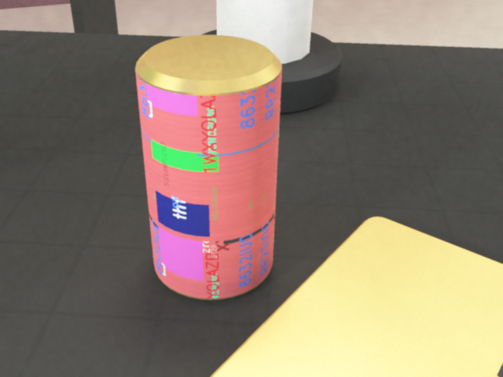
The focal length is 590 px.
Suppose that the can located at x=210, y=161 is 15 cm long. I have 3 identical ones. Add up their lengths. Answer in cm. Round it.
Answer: 45
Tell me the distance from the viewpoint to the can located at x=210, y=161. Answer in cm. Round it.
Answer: 29
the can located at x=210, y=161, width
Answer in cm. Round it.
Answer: 7
